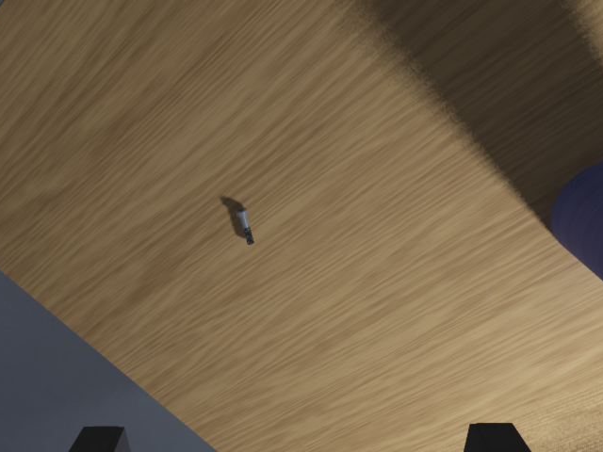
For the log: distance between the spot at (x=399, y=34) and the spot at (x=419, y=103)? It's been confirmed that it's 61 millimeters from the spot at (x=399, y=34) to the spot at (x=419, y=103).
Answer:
61 millimeters
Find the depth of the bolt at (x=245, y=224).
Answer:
421 millimeters
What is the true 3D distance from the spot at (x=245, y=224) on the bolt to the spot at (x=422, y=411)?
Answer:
340 millimeters
